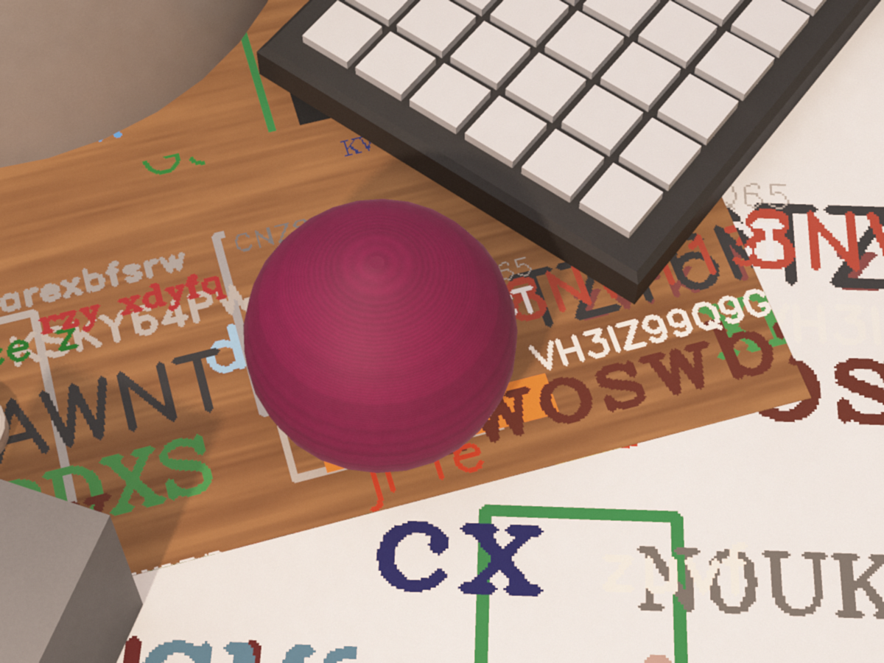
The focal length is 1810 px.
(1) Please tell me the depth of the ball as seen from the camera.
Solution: ~16.1 in
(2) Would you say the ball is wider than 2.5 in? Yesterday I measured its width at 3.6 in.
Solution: Yes
